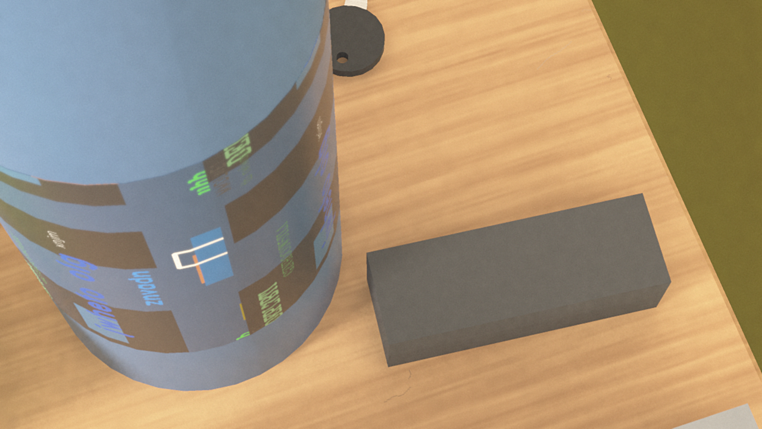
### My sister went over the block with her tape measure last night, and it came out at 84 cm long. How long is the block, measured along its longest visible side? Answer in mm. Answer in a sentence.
It looks closer to 84 millimetres, so I'd double-check that 84 cm.

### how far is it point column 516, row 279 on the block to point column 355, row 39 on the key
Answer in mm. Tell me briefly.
101 millimetres or so.

